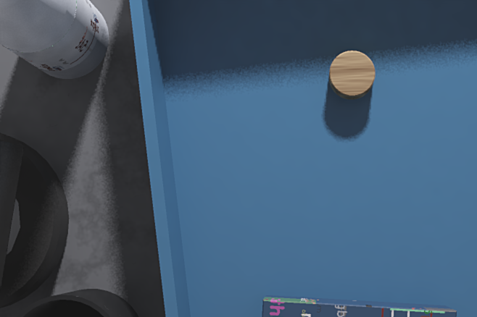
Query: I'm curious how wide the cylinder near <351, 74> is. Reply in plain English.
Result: Close to 3.2 centimetres.
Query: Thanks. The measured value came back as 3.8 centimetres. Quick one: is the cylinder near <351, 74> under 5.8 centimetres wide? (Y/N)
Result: Y.
